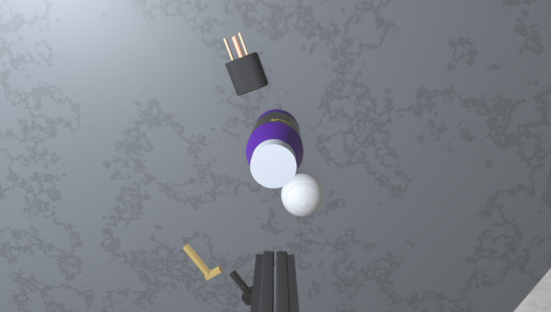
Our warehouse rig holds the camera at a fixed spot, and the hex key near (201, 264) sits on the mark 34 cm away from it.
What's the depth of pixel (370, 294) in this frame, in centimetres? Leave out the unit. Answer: 35.4
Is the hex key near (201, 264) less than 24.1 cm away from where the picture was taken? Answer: No.
